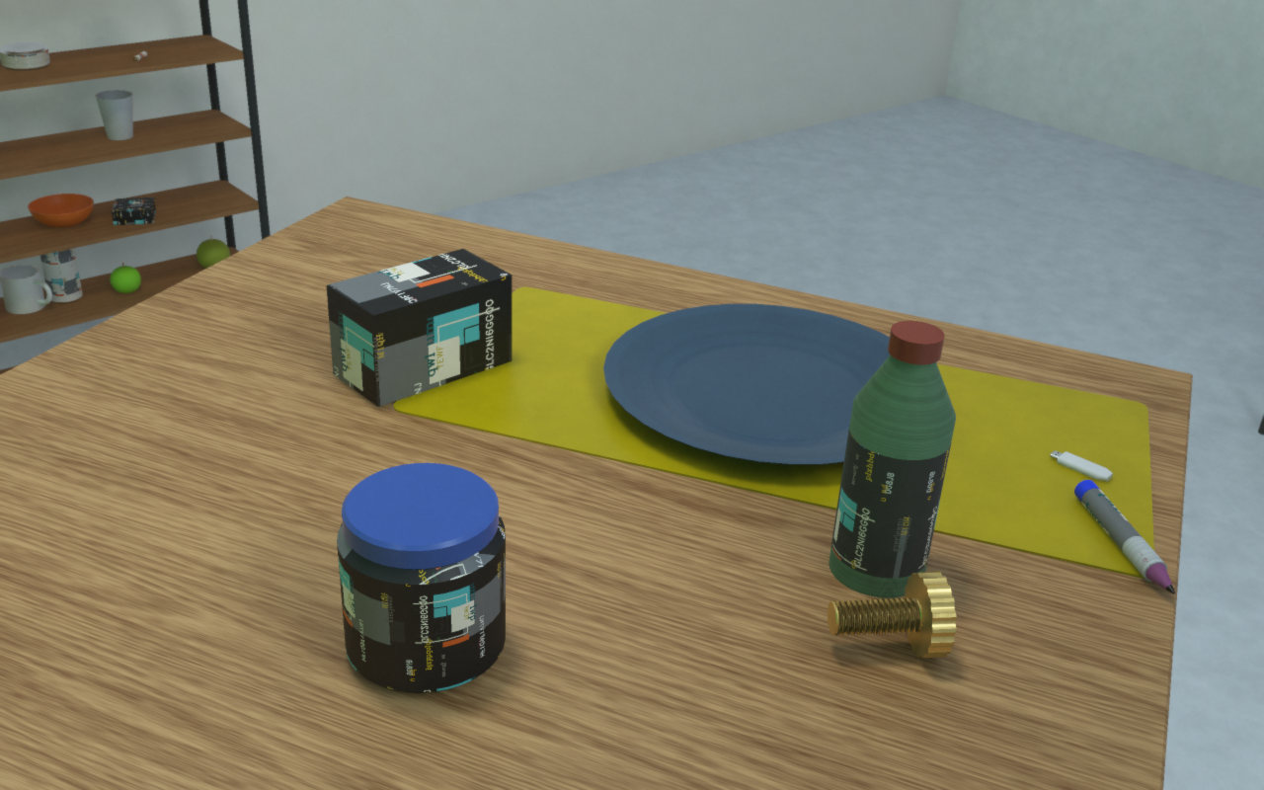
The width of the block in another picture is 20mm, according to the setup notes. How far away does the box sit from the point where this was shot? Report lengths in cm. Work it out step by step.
Actual span ≈ 9.7 cm
Edge pixels: (406, 263), (439, 385)
Span in pixels = √((439 - 406)² + (385 - 263)²) = 126 px
Focal length ≈ 1250 px
Distance from the camera = focal length × actual span / span in pixels = 1250 × 9.7 / 126 = 96.2 cm
